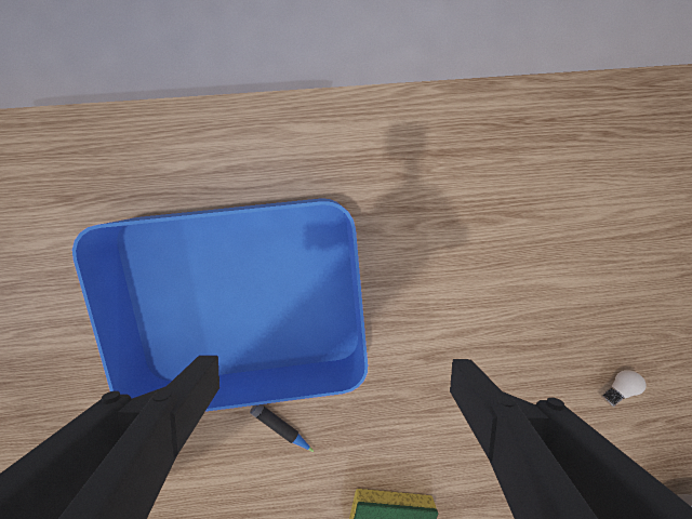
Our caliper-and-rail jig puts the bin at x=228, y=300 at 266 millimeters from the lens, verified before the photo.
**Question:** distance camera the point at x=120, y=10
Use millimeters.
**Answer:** 121 millimeters.

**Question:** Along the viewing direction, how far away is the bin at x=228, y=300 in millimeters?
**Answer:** 266 millimeters.

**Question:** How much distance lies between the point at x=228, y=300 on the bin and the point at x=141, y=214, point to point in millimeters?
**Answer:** 89 millimeters.

